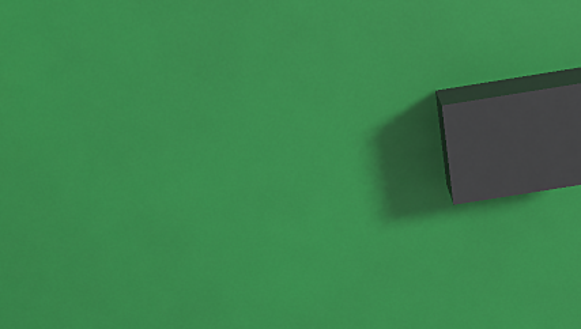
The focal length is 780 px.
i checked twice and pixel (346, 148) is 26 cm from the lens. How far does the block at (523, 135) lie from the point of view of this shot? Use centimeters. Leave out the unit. 23.7
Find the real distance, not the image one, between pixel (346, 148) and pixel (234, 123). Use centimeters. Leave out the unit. 3.8
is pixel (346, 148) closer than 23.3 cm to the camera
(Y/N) N
